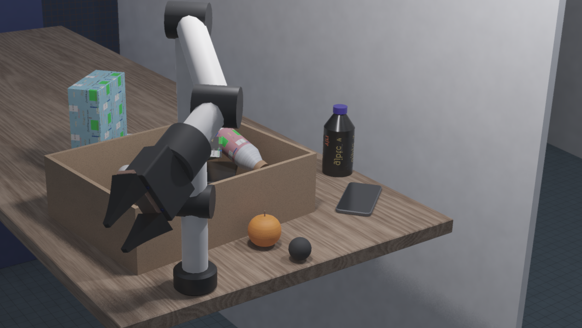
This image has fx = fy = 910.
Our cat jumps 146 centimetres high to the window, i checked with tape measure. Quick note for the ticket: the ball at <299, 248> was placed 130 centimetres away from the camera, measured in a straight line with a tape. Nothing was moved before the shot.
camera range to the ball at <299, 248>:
130 centimetres
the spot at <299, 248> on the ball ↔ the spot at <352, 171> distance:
36 centimetres
